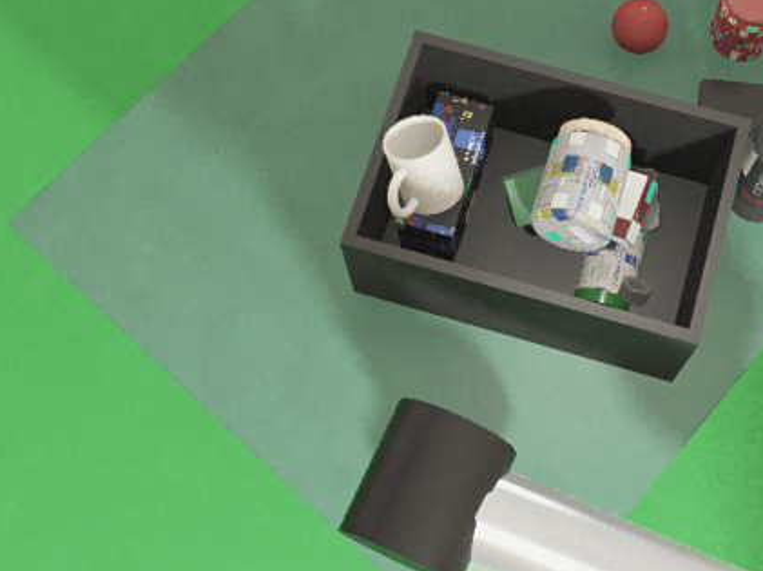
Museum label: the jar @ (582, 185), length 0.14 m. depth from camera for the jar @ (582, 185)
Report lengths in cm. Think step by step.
Real size ~ 14.0 cm (given)
Edge pixels: (564, 248), (600, 122)
Size in pixels = sqrt((600 - 564)**2 + (248 - 122)**2) = 131 px
Focal length ~ 1210 px
Distance from the camera = focal length * real size / size in pixels = 1210 * 14.0 / 131 = 129.3 cm
